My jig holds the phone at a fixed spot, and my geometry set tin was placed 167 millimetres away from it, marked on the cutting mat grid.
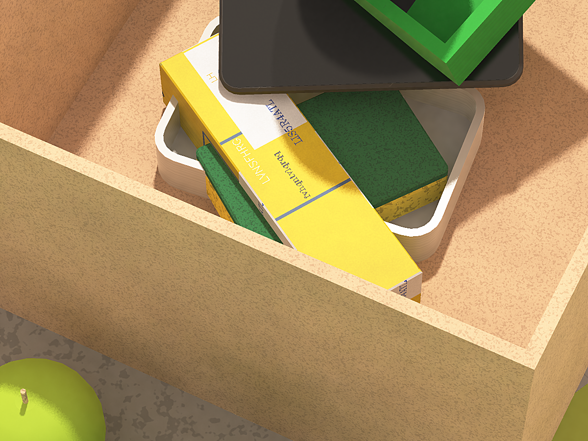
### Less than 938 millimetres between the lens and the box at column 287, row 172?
no

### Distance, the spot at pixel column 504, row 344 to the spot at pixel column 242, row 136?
246 millimetres

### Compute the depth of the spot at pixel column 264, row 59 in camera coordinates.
1121 millimetres

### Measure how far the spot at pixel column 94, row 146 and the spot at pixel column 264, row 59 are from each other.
103 millimetres

